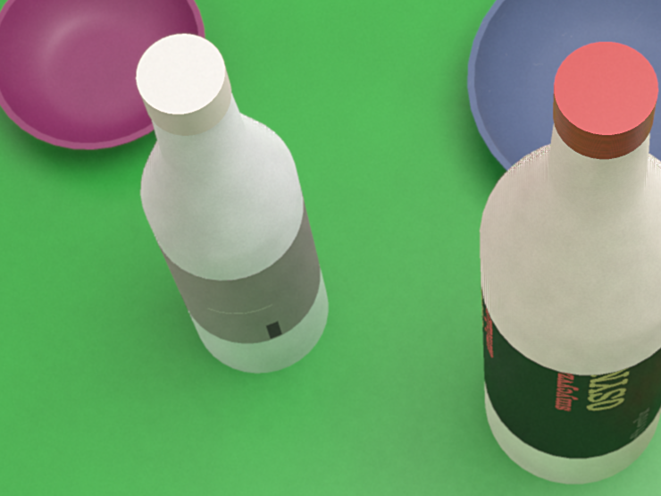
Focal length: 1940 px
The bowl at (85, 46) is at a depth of 0.92 m.
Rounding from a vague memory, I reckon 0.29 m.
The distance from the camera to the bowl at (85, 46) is 0.92 m.
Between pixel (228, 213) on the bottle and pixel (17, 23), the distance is 0.25 m.
